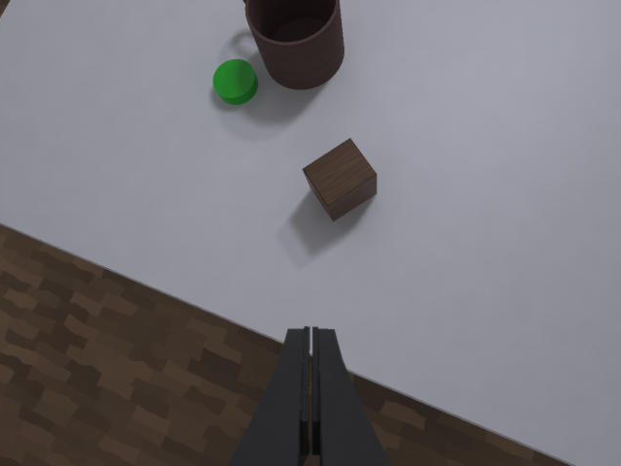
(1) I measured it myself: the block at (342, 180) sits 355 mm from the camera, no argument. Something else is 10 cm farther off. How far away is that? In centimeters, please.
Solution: That would be 45.5 cm.
